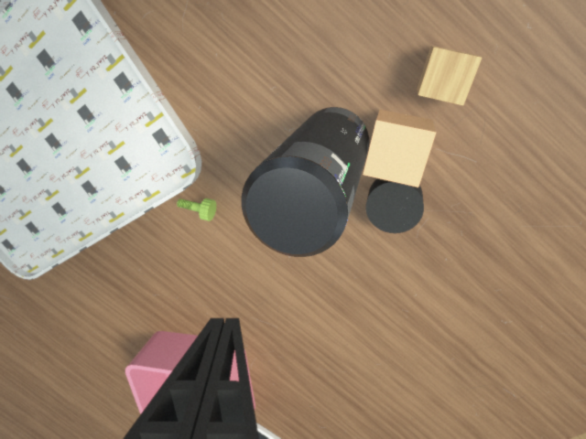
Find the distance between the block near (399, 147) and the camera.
25.2 centimetres.
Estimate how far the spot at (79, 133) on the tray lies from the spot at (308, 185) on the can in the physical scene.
27.6 centimetres.
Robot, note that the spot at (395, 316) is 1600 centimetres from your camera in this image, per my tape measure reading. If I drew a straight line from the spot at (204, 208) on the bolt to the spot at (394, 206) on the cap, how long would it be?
15.9 centimetres.
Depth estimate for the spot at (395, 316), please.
I think there's been a mix-up: it looks like 35.7 centimetres, not 1600 centimetres.
